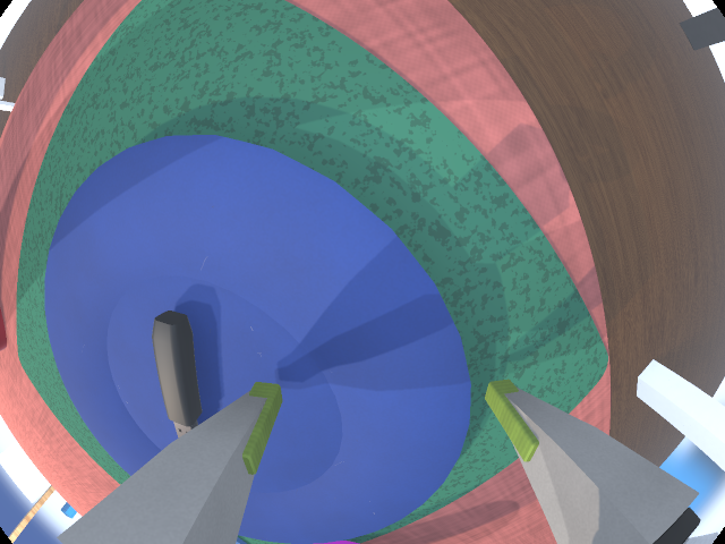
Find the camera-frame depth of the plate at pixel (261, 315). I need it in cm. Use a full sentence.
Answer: In camera coordinates, the plate at pixel (261, 315) has a depth of 7.7 cm.
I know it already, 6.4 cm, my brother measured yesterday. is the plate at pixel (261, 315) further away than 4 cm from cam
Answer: yes
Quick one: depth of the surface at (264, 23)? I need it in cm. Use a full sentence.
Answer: Relative to the camera, the surface at (264, 23) sits at a depth of 5.1 cm.
